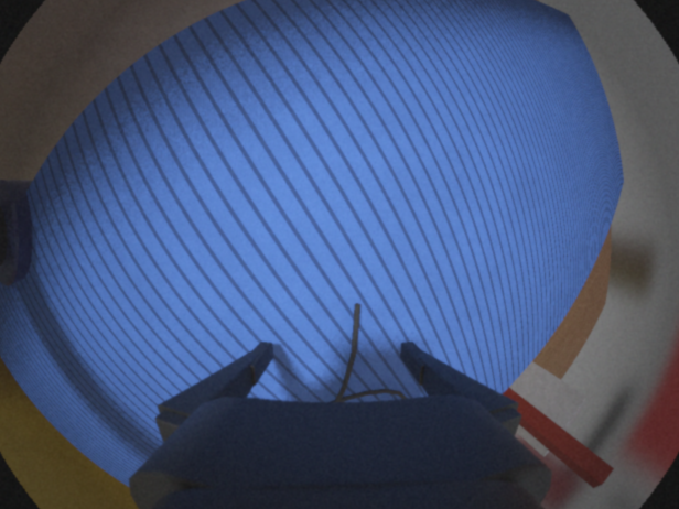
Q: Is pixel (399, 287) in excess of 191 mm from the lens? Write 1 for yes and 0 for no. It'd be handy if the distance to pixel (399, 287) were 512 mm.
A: 0
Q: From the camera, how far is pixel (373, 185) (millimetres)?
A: 144 mm
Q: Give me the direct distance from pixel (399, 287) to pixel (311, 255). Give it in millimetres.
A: 65 mm
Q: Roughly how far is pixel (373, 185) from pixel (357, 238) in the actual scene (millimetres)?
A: 34 mm
